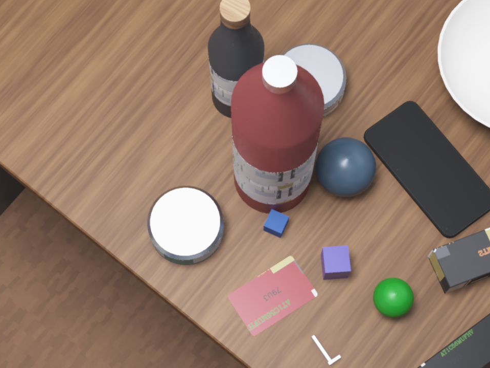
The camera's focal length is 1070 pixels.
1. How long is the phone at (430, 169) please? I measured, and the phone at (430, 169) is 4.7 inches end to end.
4.7 inches.
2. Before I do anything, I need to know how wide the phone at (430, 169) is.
Roughly 2.3 inches.
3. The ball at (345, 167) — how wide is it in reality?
Roughly 2 inches.
